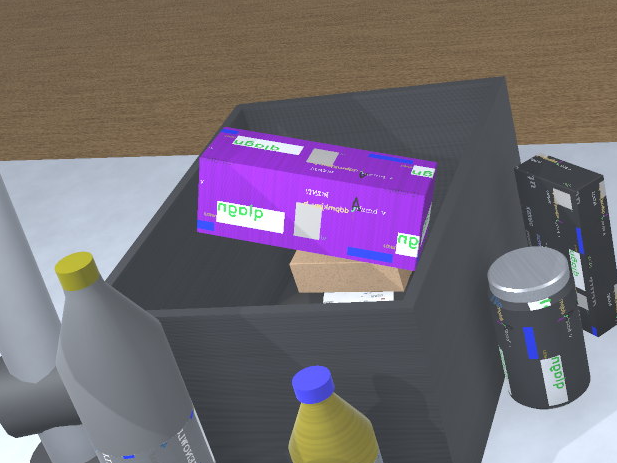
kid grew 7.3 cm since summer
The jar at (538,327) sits 106.4 cm from the camera.
